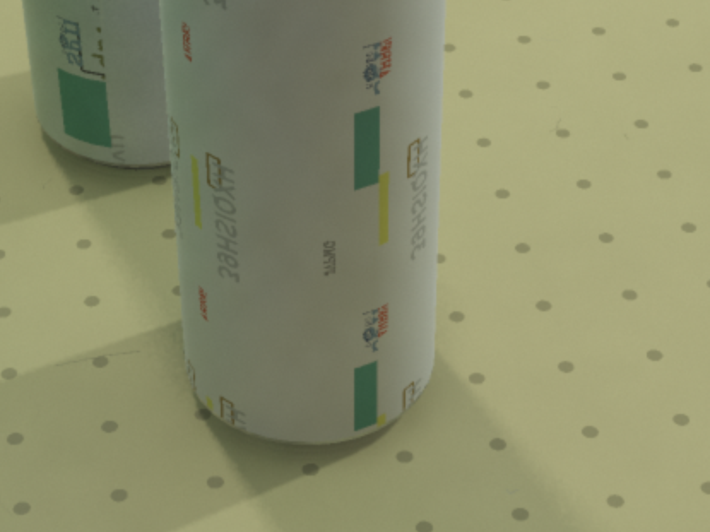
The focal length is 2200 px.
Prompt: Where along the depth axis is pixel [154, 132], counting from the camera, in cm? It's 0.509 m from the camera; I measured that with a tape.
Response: 50.9 cm.

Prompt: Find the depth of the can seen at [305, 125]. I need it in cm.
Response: 39.3 cm.

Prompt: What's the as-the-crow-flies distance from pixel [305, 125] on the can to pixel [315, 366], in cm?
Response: 6 cm.

